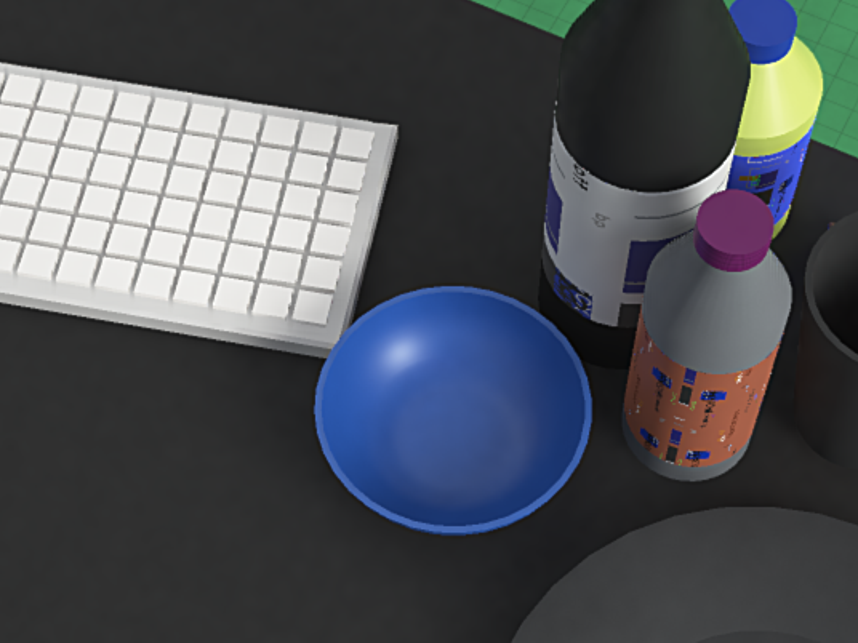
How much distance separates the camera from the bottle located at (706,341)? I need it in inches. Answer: 31.3 inches.
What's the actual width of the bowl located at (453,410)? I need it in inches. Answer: 4.8 inches.
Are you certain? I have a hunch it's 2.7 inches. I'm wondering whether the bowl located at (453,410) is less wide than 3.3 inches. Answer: No.
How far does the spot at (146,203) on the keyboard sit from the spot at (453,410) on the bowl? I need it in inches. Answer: 7.1 inches.
